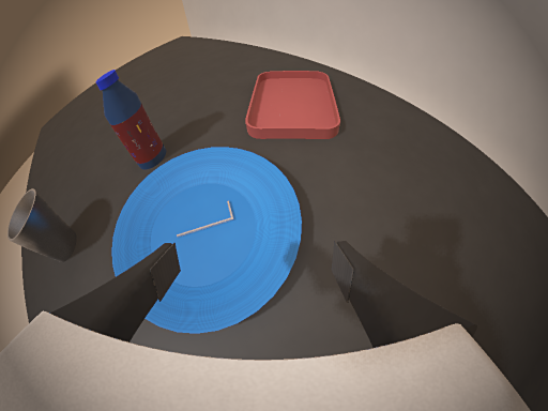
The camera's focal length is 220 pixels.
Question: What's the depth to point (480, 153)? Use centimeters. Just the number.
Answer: 29

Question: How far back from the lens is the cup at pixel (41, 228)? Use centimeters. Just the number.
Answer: 17.9

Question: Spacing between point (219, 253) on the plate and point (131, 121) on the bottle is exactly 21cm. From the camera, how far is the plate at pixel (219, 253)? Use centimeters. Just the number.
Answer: 22.9

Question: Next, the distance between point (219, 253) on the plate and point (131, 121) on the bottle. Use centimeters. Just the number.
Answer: 21

